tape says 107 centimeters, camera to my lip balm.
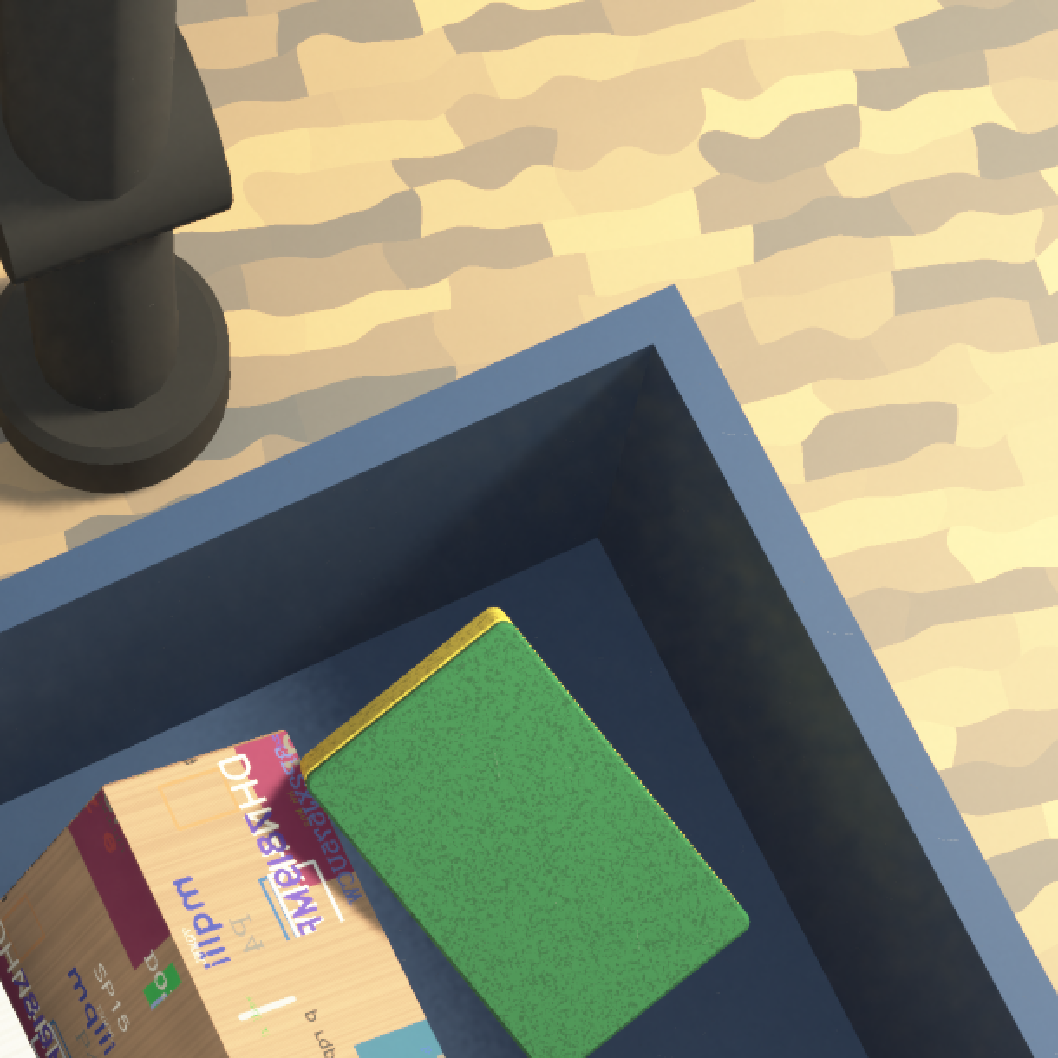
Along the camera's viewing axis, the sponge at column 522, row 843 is 98 centimeters out.
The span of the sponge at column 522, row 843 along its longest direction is 11 centimeters.
